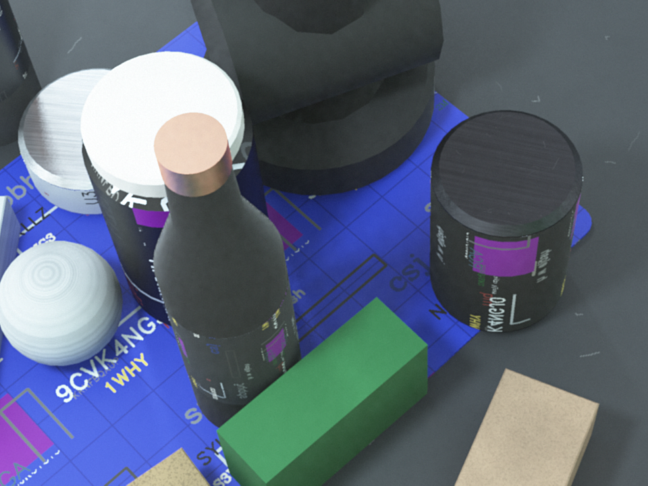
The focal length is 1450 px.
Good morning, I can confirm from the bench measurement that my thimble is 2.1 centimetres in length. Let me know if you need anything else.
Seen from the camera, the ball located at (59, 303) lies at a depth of 74 centimetres.
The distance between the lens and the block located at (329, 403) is 70.7 centimetres.
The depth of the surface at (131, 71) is 70.1 centimetres.
